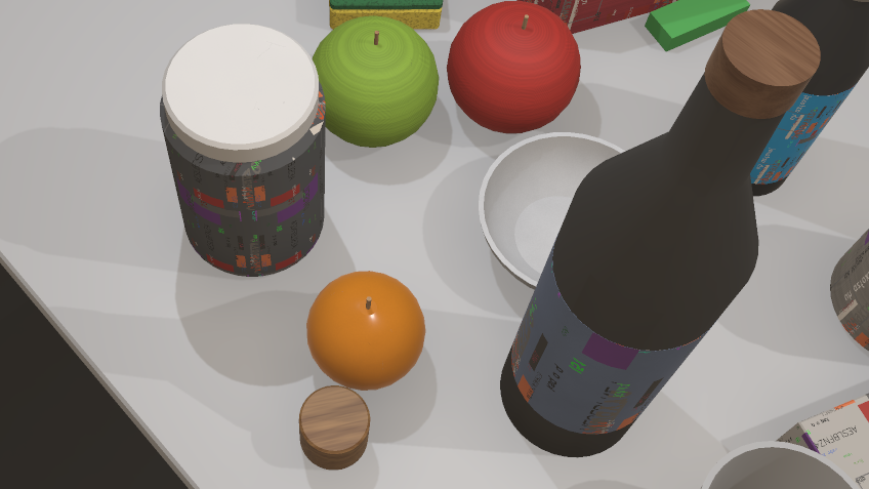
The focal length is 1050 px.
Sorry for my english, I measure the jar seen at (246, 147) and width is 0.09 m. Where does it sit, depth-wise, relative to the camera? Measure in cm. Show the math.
True span ~ 9.0 cm, as given
Endpoints: (167, 150), (324, 150)
Apparent span = 324 - 167 = 157 px
Depth = focal length * true span / apparent span = 1050 * 9.0 / 157 = 60.2 cm
